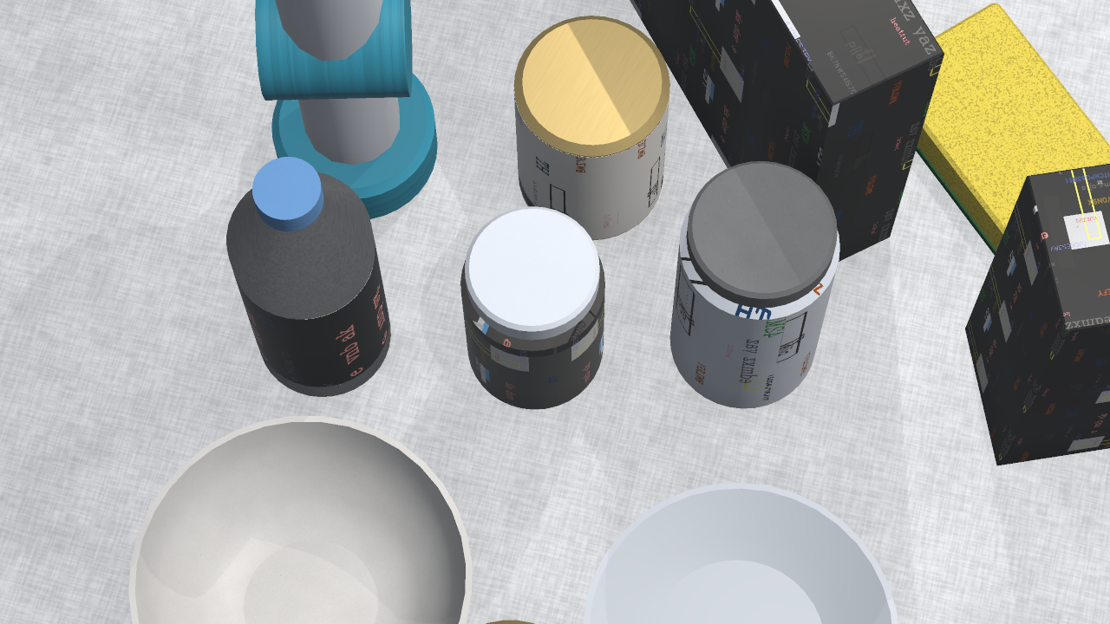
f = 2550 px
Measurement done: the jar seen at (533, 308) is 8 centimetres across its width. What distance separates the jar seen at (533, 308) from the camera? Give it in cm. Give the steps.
Physical size ≈ 8.0 cm (as stated)
Opposite edges: (463, 308), (603, 308)
Apparent size = 603 − 463 = 140 px
Distance from the camera = focal length × physical size / apparent size = 2550 × 8.0 / 140 = 145.7 cm
